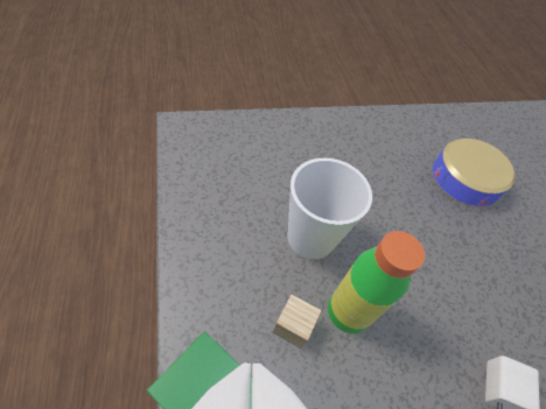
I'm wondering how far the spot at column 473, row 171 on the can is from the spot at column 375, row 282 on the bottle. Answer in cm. 24.7 centimetres or so.
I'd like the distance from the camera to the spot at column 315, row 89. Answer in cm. The depth is 164.7 centimetres.
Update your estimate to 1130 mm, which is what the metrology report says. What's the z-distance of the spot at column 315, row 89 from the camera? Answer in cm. The stated value is 113 centimetres.
